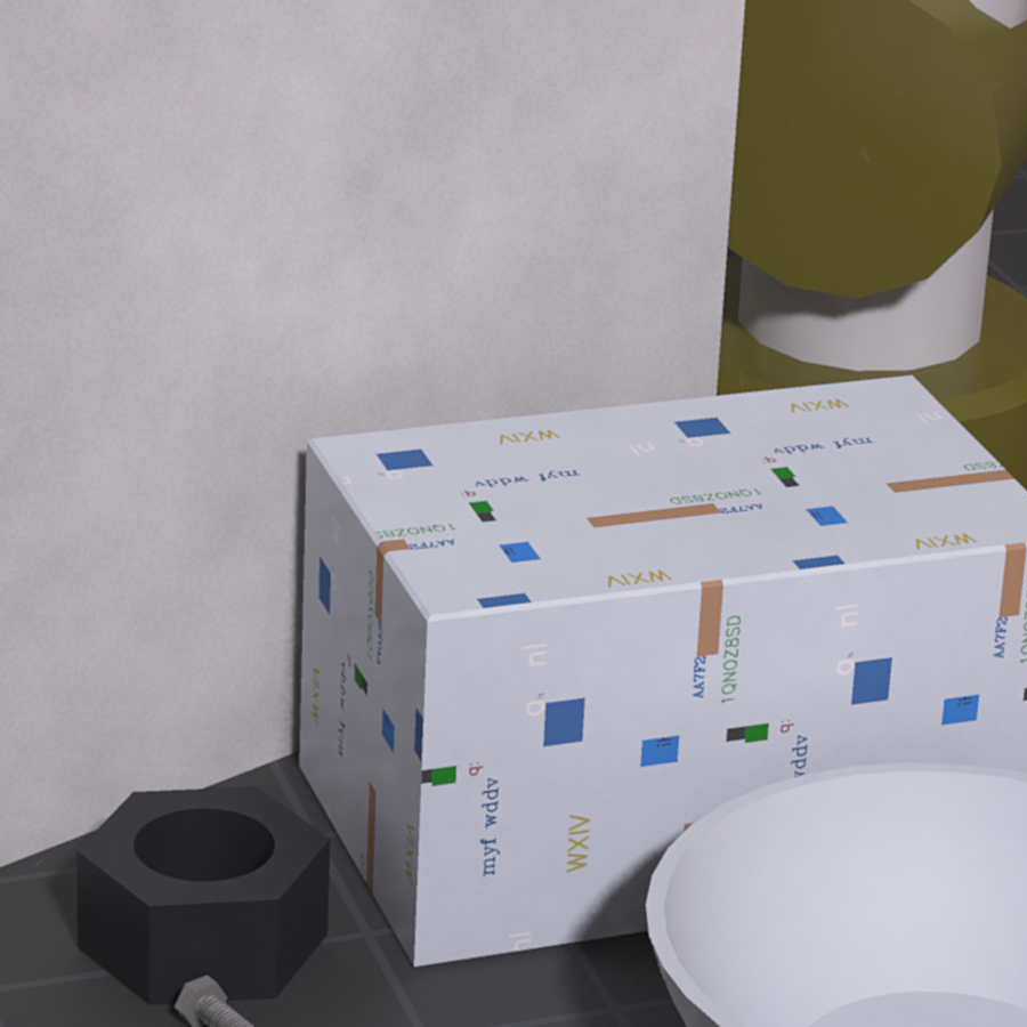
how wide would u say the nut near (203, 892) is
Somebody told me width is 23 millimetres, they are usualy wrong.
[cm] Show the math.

Depth ≈ 70.8 cm
Endpoints: (78, 901), (328, 890)
Size in the image = √((328 - 78)² + (901 - 890)²) = 250 px
Focal length ≈ 4020 px
Physical size = depth × size in the image / focal length = 70.8 × 250 / 4020 = 4.4 cm
